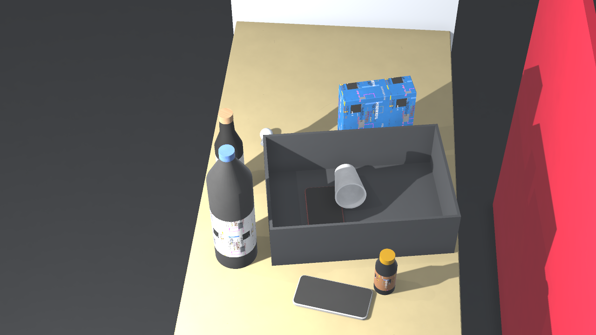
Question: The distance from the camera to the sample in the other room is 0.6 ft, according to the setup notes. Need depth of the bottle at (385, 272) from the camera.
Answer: Maybe 6 ft.

